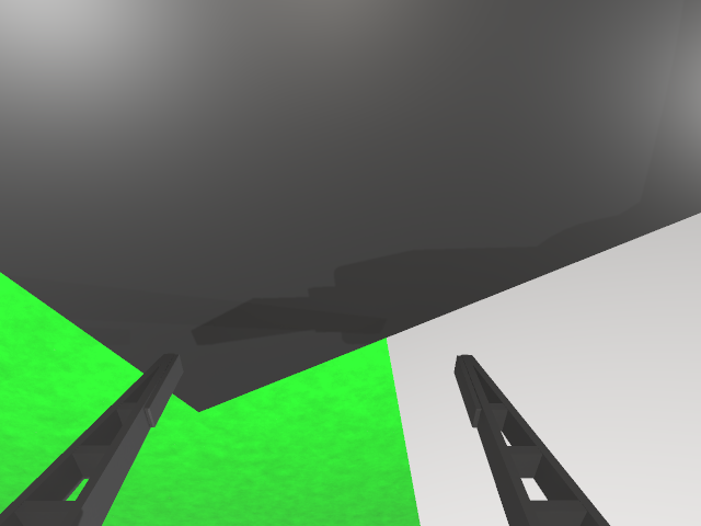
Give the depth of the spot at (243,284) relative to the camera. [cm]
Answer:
14.7 cm.
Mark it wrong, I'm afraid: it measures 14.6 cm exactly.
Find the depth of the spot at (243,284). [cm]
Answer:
14.6 cm.
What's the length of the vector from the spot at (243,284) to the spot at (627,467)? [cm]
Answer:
43.6 cm.
